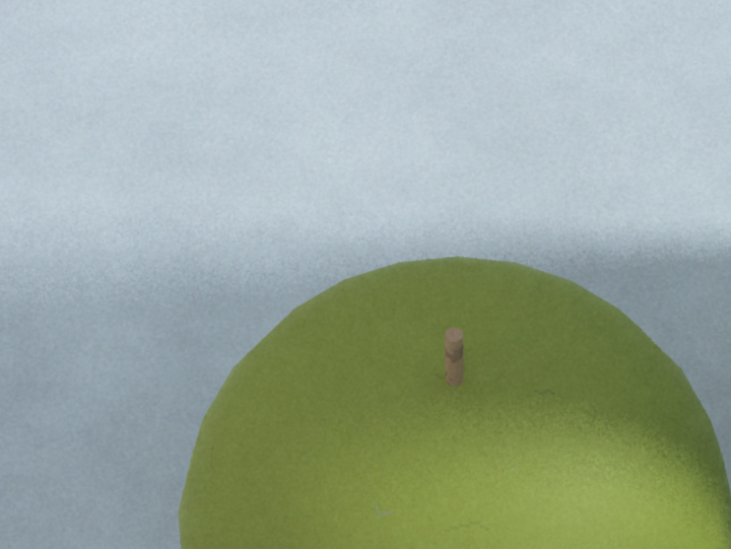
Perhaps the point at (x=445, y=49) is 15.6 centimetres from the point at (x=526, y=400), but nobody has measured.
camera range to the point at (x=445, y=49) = 55.4 centimetres
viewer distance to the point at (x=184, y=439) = 49.8 centimetres
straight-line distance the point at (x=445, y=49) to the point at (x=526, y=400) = 15.8 centimetres
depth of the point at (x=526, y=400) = 40.7 centimetres
